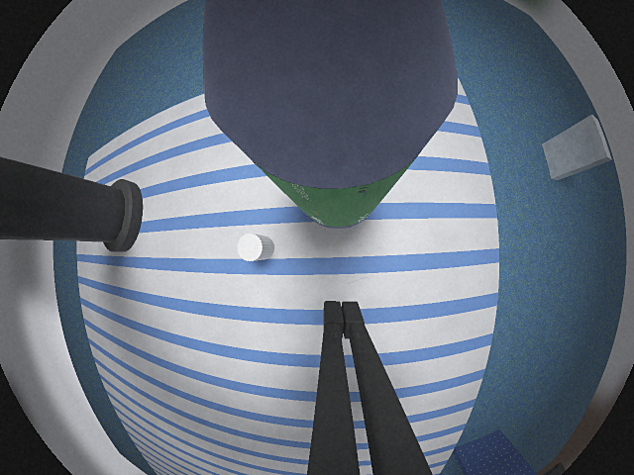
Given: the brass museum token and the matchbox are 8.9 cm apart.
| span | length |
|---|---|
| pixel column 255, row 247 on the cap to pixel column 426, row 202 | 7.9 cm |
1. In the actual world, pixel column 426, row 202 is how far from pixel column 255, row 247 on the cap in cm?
7.9 cm
